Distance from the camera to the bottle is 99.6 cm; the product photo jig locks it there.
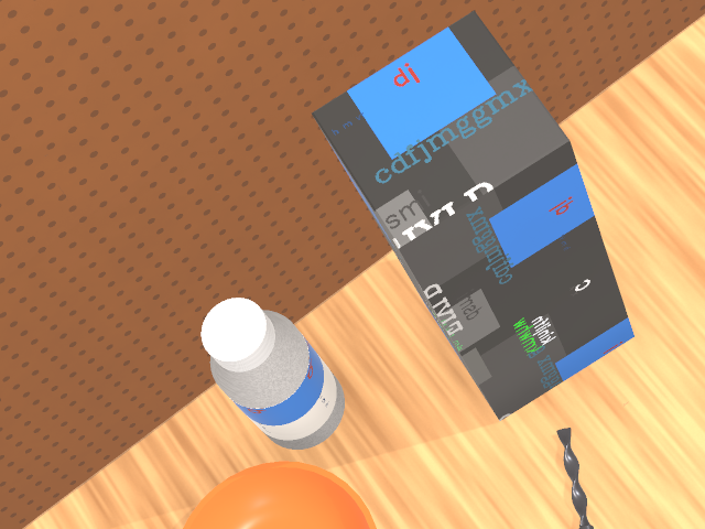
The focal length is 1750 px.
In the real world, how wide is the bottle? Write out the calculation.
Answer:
Distance from the camera ~ 99.6 cm (your figure)
Opposite edges: (236, 405), (305, 340)
Apparent size = sqrt((305 - 236)**2 + (405 - 340)**2) = 95 px
Physical size = distance from the camera * apparent size / focal length = 99.6 * 95 / 1750 = 5.4 cm
